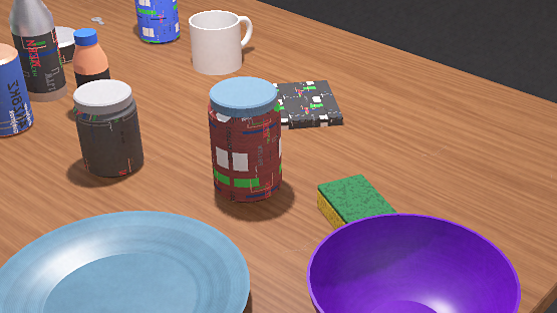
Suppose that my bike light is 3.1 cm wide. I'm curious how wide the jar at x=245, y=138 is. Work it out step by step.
Depth ≈ 85.4 cm
Endpoints: (210, 140), (280, 138)
Size in pixels = √((280 − 210)² + (140 − 138)²) = 70 px
Focal length ≈ 730 px
Physical size = depth × size in pixels / focal length = 85.4 × 70 / 730 = 8.2 cm
